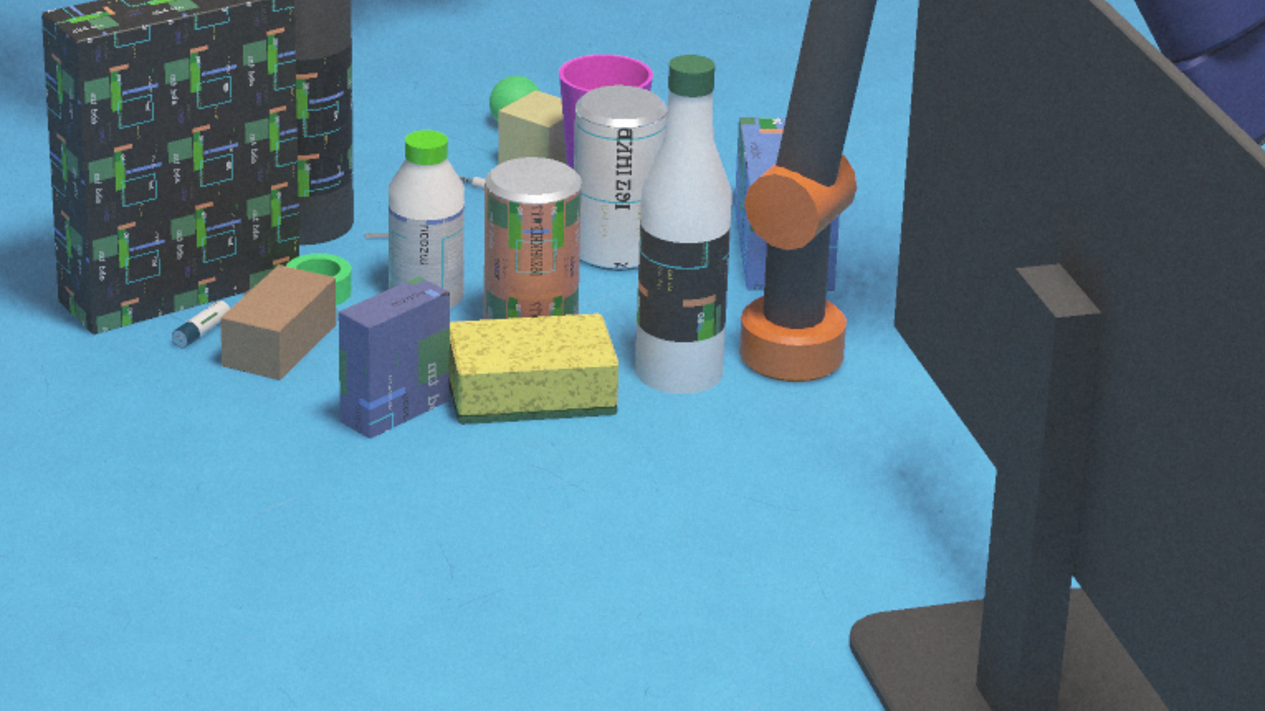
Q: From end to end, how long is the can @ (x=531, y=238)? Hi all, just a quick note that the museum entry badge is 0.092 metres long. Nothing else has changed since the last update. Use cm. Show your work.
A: Distance ~ 205.2 cm
Opposite edges: (531, 317), (533, 158)
Span in pixels = sqrt((533 - 531)**2 + (317 - 158)**2) = 159 px
Focal length ~ 2990 px
Real span = distance * span in pixels / focal length = 205.2 * 159 / 2990 = 10.9 cm
